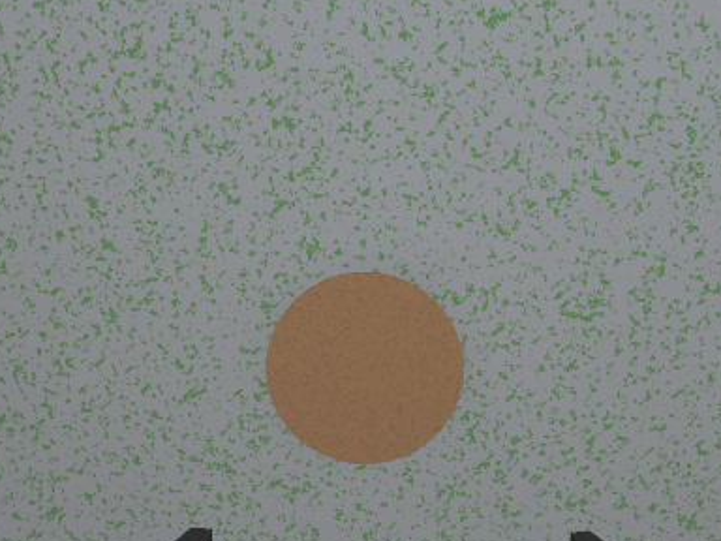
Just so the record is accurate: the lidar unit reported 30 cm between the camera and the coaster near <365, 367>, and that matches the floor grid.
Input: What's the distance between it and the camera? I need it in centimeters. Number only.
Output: 30
